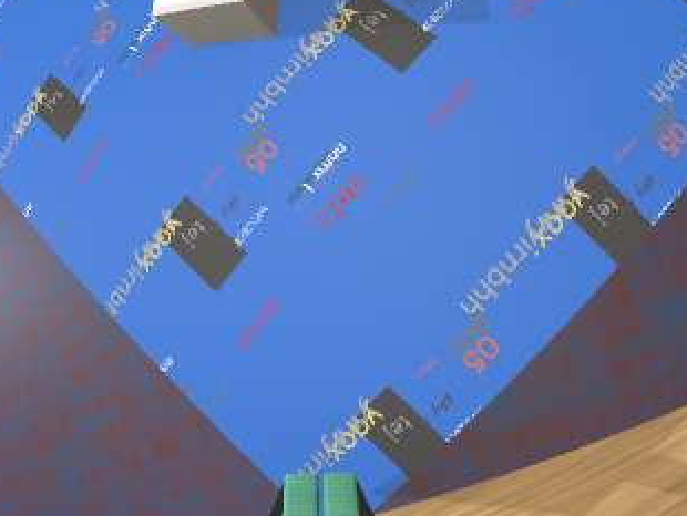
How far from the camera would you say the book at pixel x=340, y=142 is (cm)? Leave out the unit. 12.2
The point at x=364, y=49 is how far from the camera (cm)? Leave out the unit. 12.2
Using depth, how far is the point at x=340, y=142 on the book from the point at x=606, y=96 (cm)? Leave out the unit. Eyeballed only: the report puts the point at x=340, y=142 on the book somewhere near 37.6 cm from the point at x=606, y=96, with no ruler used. 6.4
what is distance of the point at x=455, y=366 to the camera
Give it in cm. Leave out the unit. 11.5
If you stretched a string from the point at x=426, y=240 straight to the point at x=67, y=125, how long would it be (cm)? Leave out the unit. 11.1
